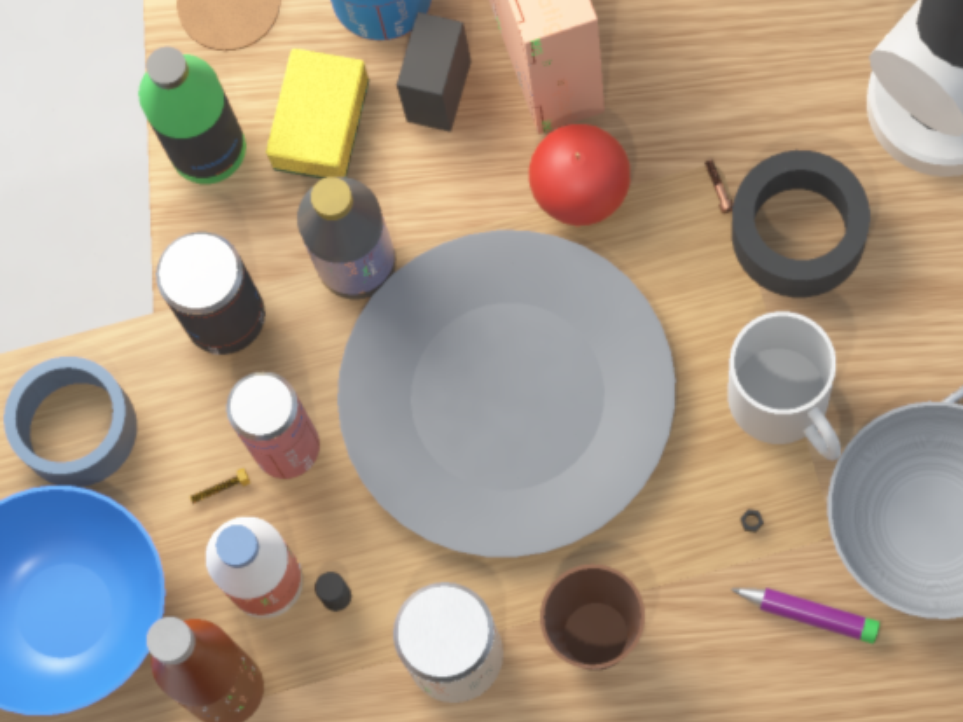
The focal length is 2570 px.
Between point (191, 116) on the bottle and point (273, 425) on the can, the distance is 0.26 metres.
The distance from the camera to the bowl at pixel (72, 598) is 1.99 metres.
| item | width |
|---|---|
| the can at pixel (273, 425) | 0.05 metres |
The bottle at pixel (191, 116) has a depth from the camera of 1.98 metres.
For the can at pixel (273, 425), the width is 0.05 metres.
